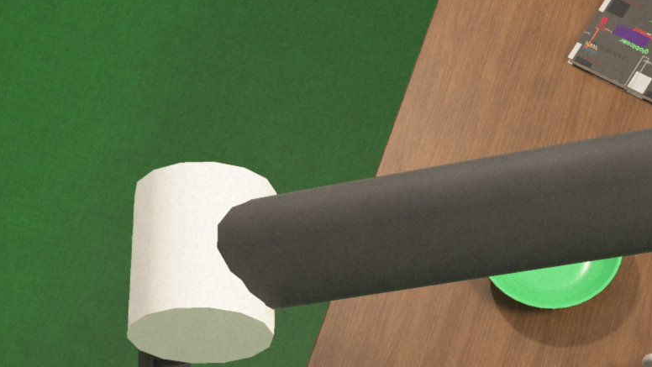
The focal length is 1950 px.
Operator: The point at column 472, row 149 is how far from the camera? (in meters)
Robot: about 2.08 m
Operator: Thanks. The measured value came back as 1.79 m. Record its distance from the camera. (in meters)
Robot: 1.79 m
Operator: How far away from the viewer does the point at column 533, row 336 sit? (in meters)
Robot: about 1.7 m
